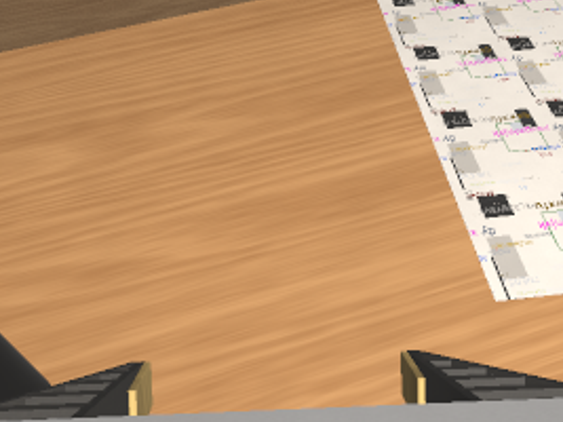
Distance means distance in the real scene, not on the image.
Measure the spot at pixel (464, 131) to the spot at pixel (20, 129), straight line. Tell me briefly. 31.3 cm
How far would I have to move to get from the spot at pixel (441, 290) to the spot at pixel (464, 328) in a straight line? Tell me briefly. I'd say 2.3 cm.
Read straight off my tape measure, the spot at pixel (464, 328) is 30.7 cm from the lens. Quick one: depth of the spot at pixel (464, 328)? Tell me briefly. 30.7 cm.
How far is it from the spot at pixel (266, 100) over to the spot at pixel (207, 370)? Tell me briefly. 21.2 cm
